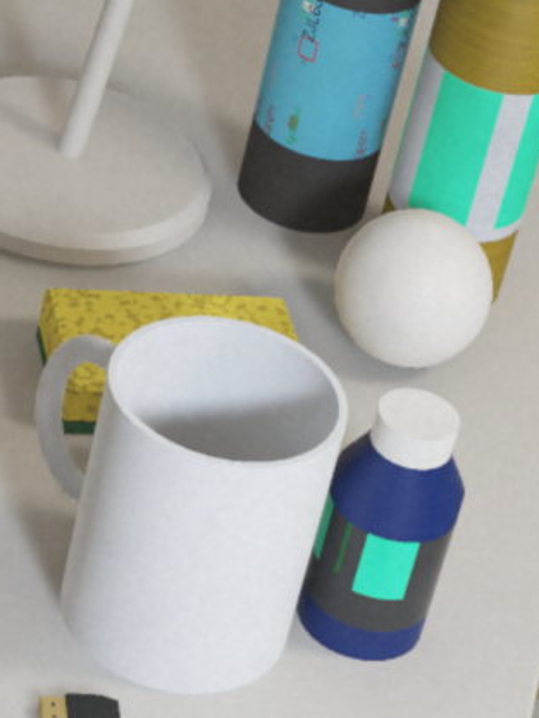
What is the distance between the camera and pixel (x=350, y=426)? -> 47.1 inches
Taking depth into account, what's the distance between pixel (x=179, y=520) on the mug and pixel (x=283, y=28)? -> 13 inches
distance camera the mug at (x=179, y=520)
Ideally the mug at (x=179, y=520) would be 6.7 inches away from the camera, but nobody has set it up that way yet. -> 39.4 inches
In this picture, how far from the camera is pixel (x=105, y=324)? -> 46.2 inches
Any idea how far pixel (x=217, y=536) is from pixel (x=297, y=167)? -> 12.5 inches
